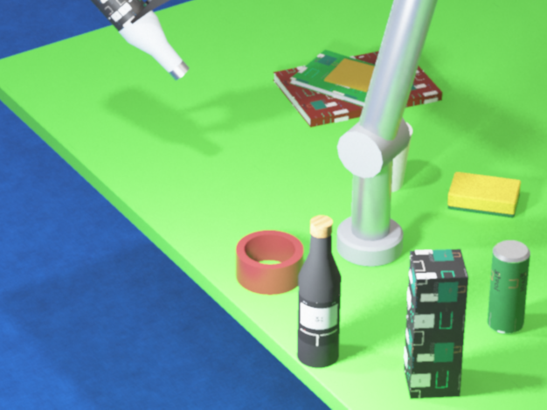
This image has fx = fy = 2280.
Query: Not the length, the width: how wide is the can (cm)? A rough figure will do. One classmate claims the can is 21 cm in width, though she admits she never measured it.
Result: 5
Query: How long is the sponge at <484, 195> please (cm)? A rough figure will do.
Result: 11
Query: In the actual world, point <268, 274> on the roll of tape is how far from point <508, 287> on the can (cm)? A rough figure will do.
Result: 36
